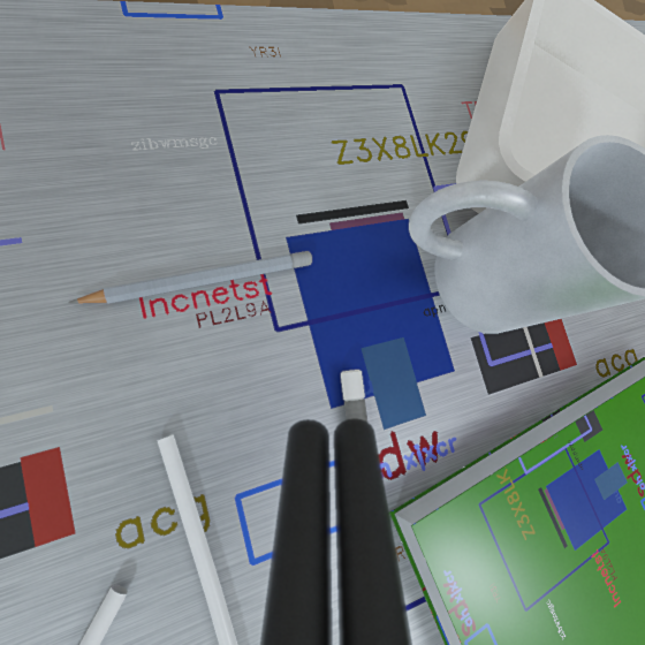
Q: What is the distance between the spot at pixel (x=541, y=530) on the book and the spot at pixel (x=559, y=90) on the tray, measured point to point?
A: 27.9 centimetres
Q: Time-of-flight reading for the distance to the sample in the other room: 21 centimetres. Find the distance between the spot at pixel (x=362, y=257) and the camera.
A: 21.3 centimetres
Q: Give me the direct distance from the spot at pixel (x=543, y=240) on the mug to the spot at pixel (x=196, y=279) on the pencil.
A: 14.4 centimetres
